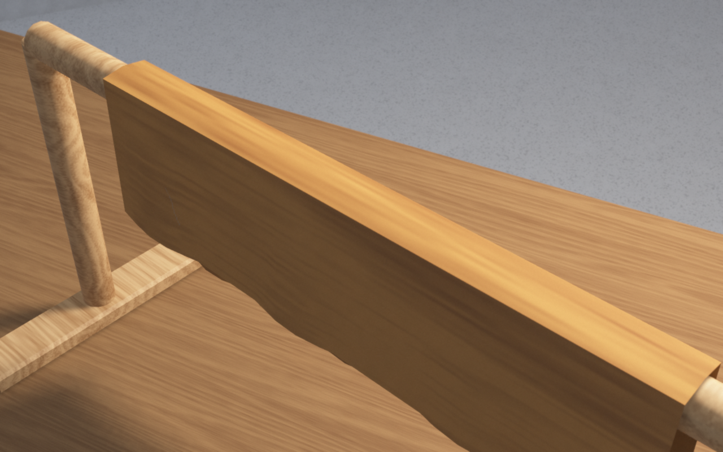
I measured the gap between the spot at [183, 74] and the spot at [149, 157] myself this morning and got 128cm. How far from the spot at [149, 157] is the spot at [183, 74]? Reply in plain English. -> The answer is 128cm.
